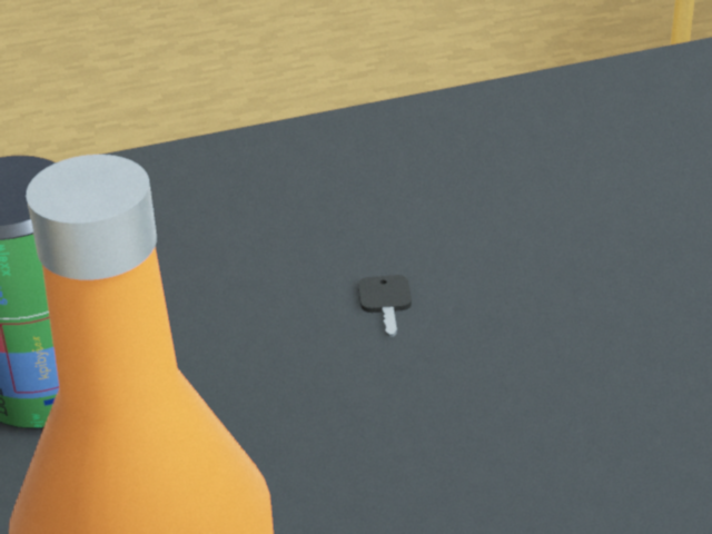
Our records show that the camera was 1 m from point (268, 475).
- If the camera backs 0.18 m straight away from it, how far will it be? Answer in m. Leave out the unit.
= 1.18
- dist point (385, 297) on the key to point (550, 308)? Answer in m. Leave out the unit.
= 0.122
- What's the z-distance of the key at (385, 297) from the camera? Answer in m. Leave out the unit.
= 1.139
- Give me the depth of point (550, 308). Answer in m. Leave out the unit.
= 1.131
